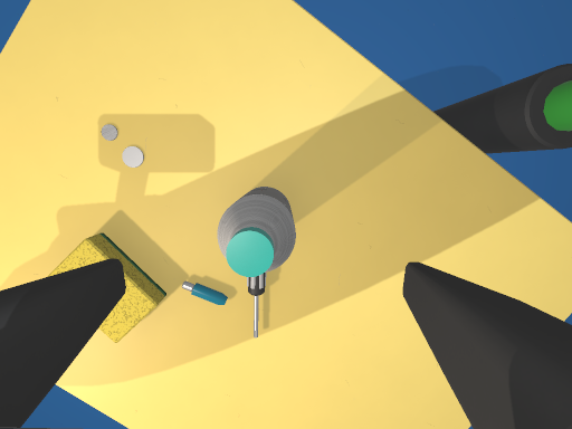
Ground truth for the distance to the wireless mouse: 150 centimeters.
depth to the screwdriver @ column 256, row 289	37.4 centimeters
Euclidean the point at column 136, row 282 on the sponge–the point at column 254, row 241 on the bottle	22.8 centimeters
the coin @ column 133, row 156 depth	36.8 centimeters
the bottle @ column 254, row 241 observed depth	20.1 centimeters
